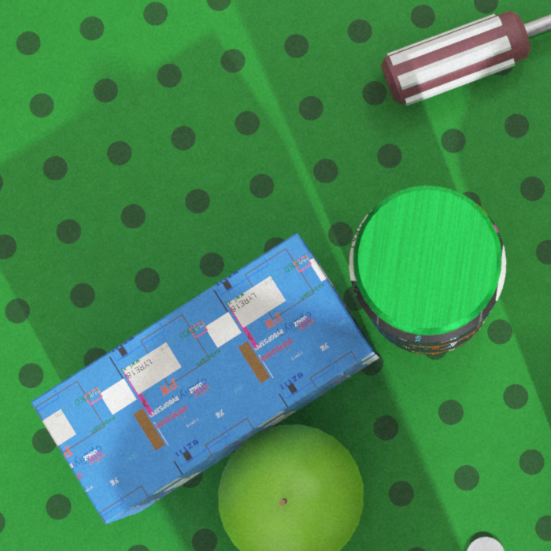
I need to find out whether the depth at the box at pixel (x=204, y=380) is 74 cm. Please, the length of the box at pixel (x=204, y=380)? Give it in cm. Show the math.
Depth ≈ 61.5 cm
Edges: (70, 466), (339, 295)
Size in pixels = √((339 - 70)² + (466 - 295)²) = 319 px
Focal length ≈ 1450 px
Actual size = depth × size in pixels / focal length = 61.5 × 319 / 1450 = 13.5 cm
